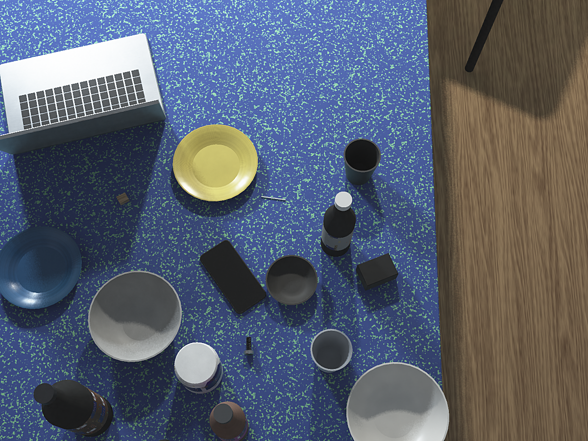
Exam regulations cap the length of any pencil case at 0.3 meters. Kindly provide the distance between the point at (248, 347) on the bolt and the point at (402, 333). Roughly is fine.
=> 0.3 meters
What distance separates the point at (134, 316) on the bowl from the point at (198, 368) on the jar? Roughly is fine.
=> 0.2 meters
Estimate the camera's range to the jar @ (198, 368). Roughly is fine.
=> 1.3 meters
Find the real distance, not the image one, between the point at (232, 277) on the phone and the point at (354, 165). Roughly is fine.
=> 0.4 meters
